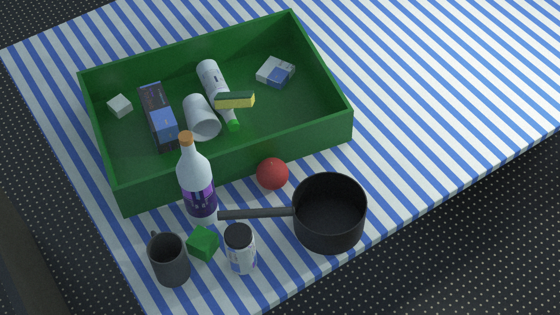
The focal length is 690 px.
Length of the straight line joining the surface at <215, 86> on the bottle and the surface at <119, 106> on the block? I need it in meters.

0.26 m

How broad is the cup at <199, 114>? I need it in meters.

0.07 m

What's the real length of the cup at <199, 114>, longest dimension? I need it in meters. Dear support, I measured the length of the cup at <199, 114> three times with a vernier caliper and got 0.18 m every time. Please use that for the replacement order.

0.18 m

